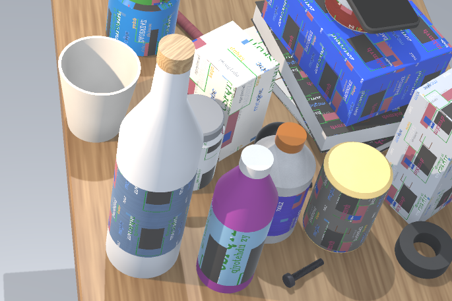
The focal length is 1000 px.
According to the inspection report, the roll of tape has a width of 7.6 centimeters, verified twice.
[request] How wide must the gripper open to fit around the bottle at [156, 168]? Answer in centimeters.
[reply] 8.9
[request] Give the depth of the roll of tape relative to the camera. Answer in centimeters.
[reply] 131.9
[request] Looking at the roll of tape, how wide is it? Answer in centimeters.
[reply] 7.6
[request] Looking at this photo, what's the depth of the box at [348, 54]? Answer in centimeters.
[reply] 134.9
